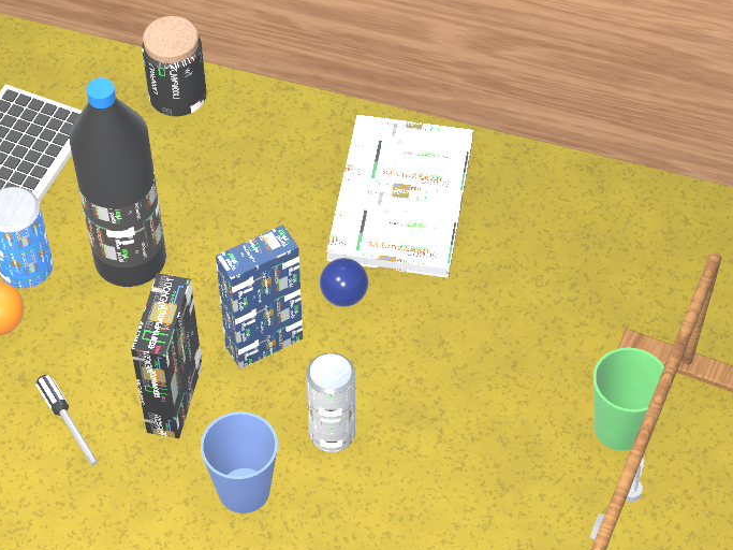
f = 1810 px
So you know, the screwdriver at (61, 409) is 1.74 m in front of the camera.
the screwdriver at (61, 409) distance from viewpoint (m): 1.74
